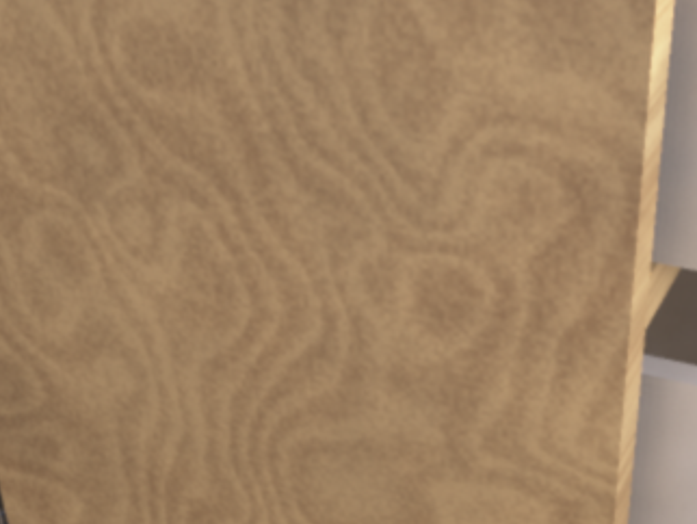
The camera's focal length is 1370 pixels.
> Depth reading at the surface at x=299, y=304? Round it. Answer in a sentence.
In camera coordinates, the surface at x=299, y=304 has a depth of 31 cm.
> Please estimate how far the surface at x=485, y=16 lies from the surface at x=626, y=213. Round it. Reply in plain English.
Straight-line distance, the surface at x=485, y=16 to the surface at x=626, y=213: 5 cm.
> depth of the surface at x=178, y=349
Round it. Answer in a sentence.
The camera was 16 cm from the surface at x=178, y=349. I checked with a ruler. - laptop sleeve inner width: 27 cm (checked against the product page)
Relative to the camera, the surface at x=178, y=349 sits at a depth of 16 cm.
